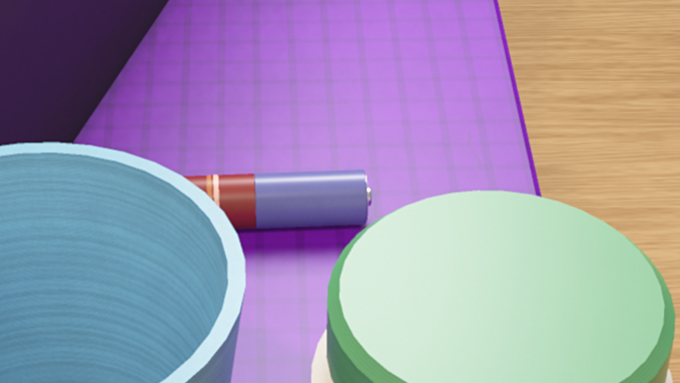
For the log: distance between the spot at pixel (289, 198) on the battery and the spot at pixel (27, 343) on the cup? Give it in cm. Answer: approx. 11 cm
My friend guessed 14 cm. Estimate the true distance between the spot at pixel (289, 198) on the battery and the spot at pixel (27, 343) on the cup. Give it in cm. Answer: approx. 11 cm
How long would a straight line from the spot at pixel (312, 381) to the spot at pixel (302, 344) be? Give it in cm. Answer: approx. 13 cm
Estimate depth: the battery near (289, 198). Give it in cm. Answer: approx. 44 cm
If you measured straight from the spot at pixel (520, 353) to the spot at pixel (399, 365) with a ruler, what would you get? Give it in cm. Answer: approx. 2 cm
